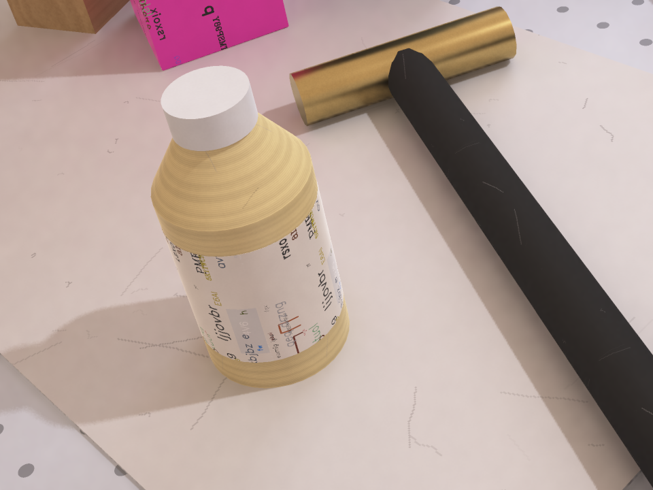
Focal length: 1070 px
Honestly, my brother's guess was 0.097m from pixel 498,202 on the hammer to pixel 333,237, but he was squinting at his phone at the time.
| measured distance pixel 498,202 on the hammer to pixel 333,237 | 0.077m |
